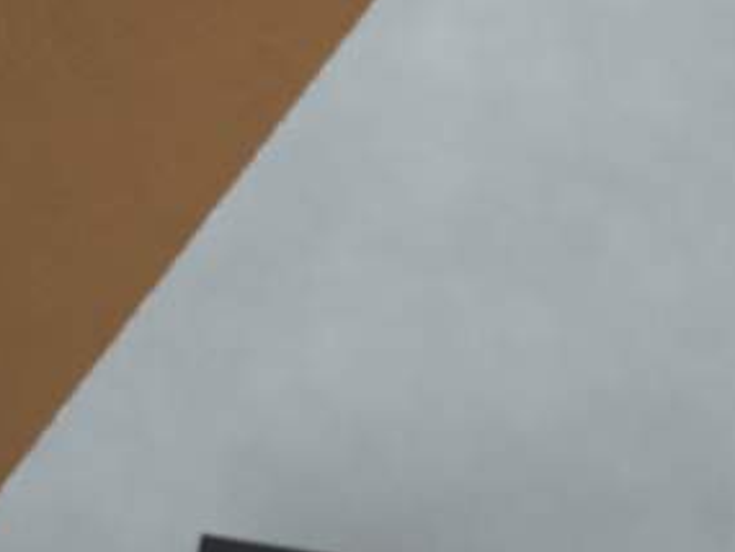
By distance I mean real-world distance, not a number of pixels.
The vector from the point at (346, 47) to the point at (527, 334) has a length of 160mm.
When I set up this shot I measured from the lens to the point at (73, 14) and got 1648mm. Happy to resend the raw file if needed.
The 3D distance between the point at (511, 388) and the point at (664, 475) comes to 64mm.
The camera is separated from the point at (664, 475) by 320mm.
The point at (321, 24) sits 1622mm from the camera.
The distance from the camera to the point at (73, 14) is 1648mm.
